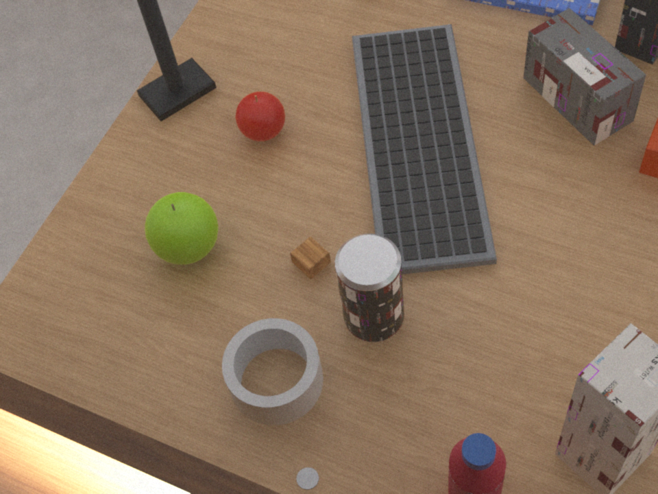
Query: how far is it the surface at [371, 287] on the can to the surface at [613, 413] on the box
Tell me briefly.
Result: Looks like 262mm.
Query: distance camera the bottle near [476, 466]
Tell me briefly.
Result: Depth: 873mm.
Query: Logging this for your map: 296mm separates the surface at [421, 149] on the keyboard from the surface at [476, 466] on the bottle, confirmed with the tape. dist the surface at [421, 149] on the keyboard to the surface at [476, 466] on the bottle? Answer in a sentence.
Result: I'll go with the given 296mm.
